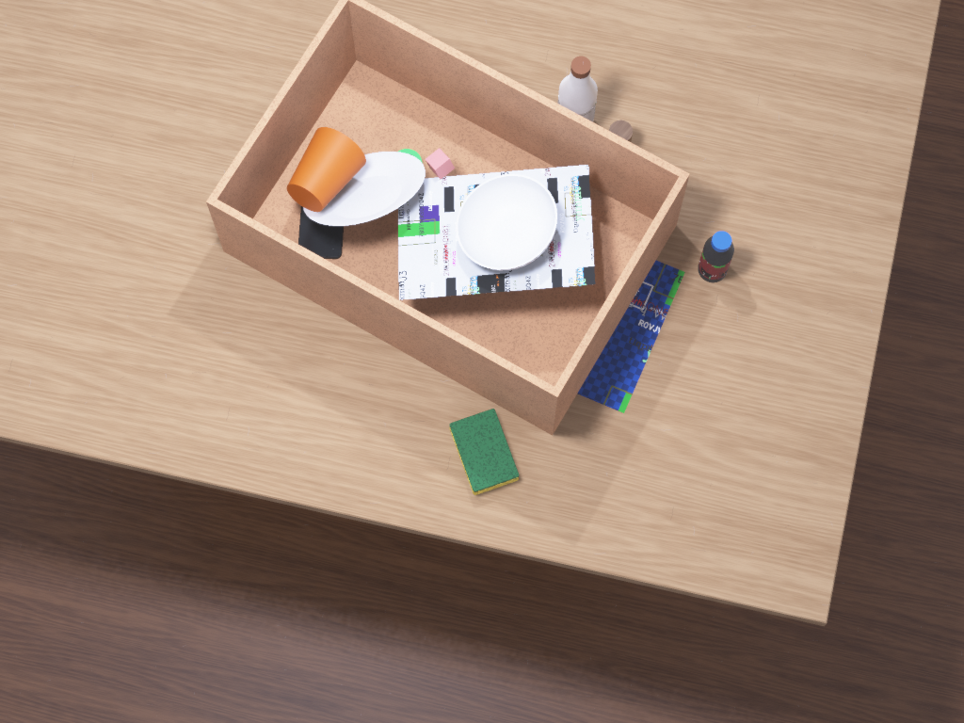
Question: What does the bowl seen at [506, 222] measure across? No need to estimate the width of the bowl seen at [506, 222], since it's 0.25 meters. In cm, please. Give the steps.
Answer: Real size = 25.0 cm (your figure)
Answer: 25.0 cm
